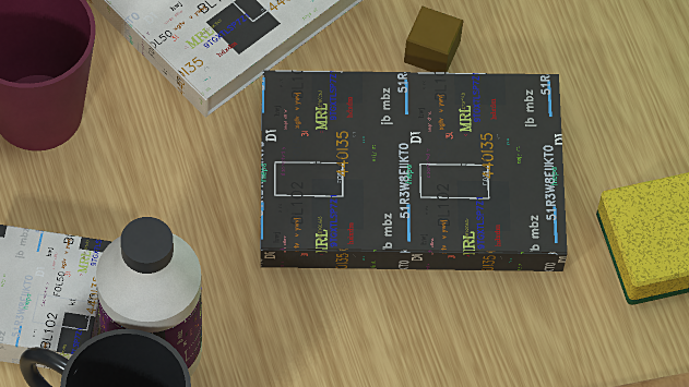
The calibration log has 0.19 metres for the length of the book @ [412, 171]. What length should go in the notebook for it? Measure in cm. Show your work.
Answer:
Physical span: about 19.0 cm (your figure)
There's nothing to calculate: the length is 19.0 cm.
